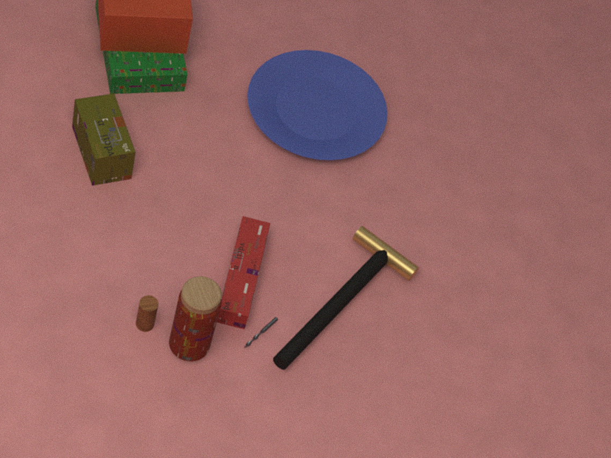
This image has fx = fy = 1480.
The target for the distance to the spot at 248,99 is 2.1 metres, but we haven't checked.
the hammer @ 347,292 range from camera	2.2 metres
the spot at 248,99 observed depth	2.4 metres
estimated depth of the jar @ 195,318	2 metres
